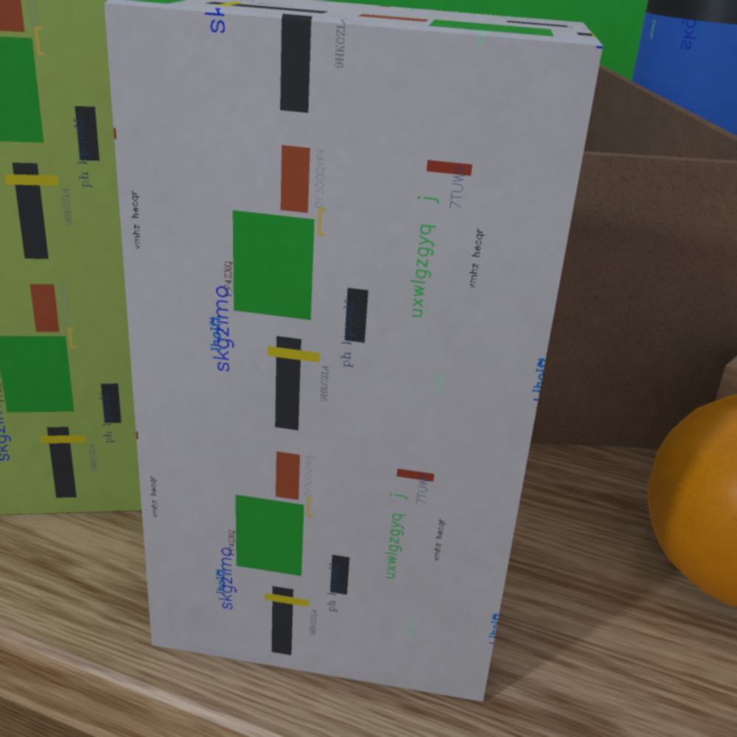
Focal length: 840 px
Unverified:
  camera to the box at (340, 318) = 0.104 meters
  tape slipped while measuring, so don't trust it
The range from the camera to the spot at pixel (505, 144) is 0.16 meters.
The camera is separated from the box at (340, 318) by 0.182 meters.
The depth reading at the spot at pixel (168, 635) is 0.234 meters.
